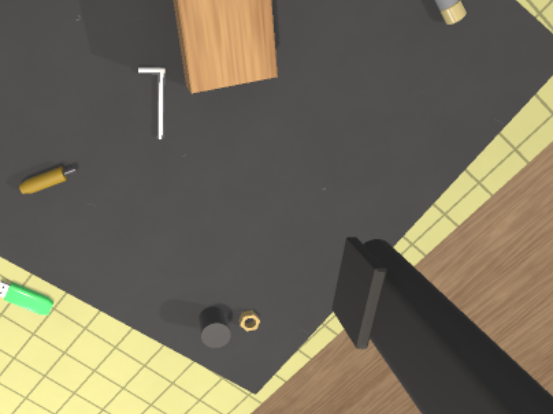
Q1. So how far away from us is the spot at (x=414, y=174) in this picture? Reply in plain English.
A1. About 42.8 centimetres from the camera.

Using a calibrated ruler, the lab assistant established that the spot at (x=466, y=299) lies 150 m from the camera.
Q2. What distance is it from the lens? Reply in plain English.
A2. It looks closer to 150.8 centimetres, so I'd double-check that 150 m.

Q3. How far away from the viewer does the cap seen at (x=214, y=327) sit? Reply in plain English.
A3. Maybe 40.2 centimetres.

